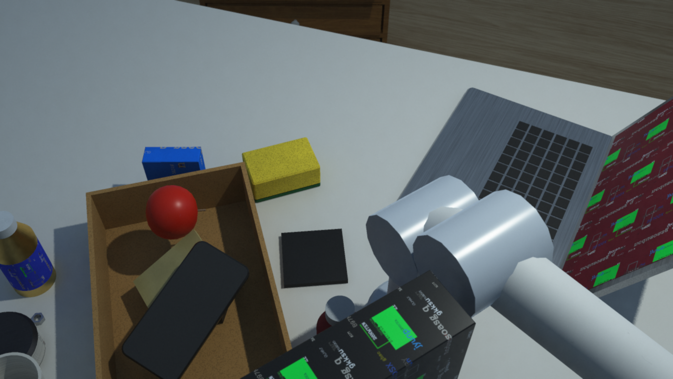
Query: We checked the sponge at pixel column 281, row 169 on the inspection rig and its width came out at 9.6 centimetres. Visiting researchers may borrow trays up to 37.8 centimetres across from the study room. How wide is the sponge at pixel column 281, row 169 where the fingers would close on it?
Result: 9.6 centimetres
